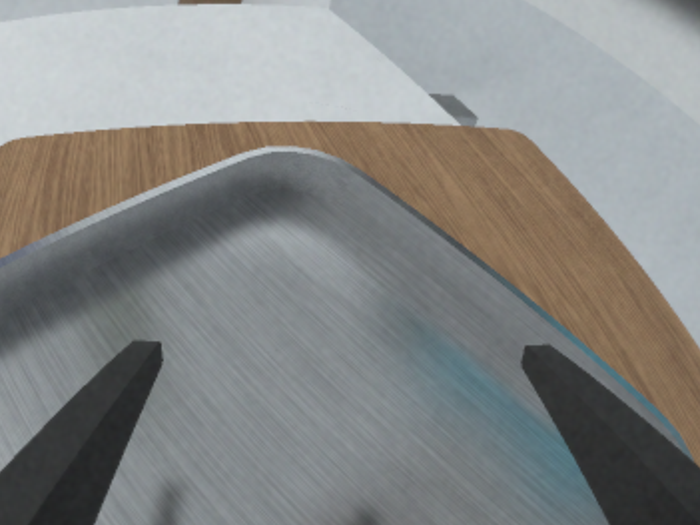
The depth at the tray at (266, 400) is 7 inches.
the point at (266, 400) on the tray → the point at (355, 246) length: 4 inches.
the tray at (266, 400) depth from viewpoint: 7 inches.
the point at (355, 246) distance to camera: 10 inches.
